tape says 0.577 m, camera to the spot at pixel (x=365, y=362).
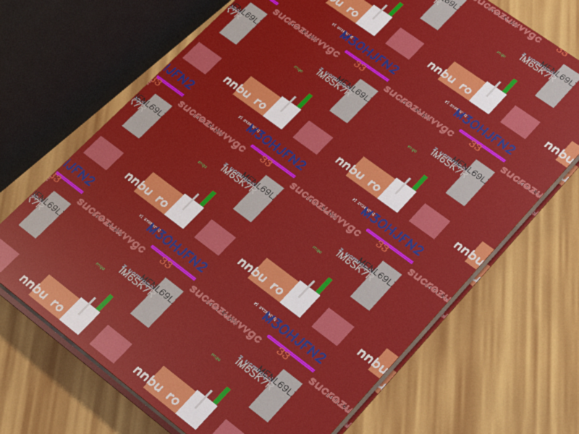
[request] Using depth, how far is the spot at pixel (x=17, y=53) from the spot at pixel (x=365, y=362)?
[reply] The direct distance between the spot at pixel (x=17, y=53) and the spot at pixel (x=365, y=362) works out to 0.155 m.
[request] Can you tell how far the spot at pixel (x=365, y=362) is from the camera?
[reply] Seen from the camera, the spot at pixel (x=365, y=362) lies at a depth of 0.577 m.
